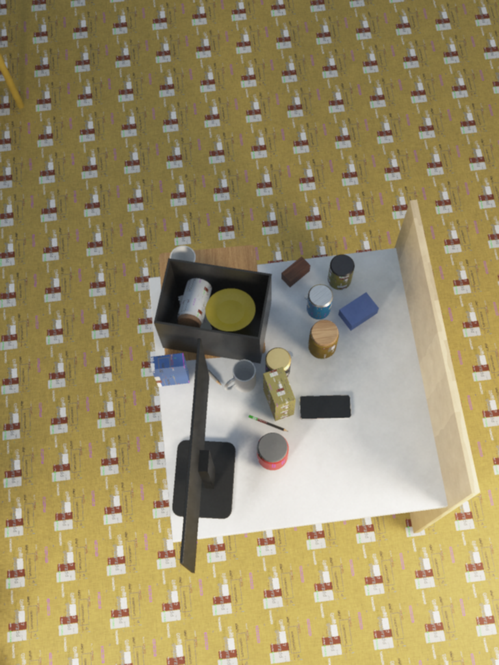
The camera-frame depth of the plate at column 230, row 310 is 245cm.
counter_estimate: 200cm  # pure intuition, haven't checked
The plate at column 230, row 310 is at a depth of 245cm.
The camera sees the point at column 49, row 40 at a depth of 368cm.
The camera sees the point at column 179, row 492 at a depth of 240cm.
